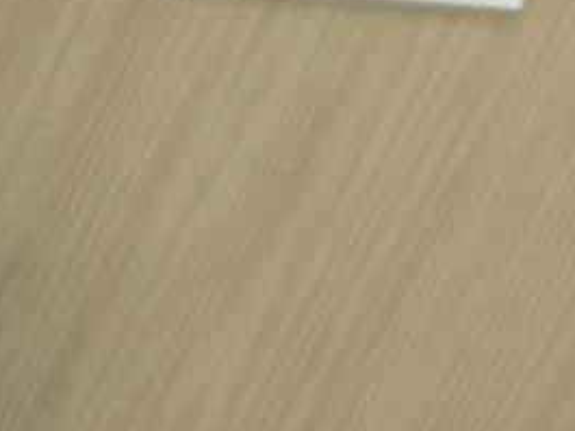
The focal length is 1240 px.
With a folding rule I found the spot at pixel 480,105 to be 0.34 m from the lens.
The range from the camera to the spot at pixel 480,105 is 0.34 m.
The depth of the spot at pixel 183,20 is 0.343 m.
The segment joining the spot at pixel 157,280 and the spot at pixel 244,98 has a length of 0.058 m.
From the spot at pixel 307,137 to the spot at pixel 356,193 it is 0.021 m.
